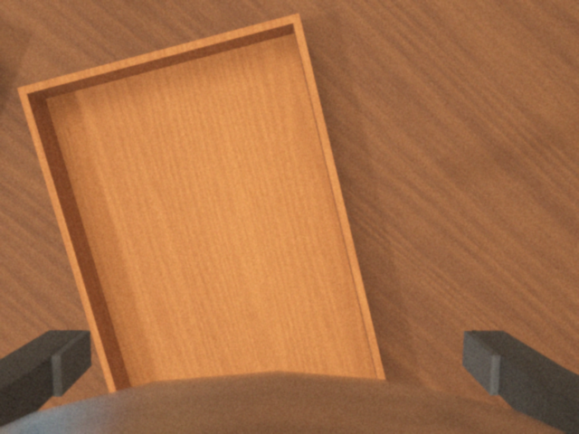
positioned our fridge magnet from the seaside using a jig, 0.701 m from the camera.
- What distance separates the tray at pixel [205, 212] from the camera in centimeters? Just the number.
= 25.4
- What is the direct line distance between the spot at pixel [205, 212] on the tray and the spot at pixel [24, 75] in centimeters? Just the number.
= 12.7
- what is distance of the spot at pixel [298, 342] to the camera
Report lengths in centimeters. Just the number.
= 26.1
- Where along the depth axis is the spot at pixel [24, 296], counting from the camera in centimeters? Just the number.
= 26.5
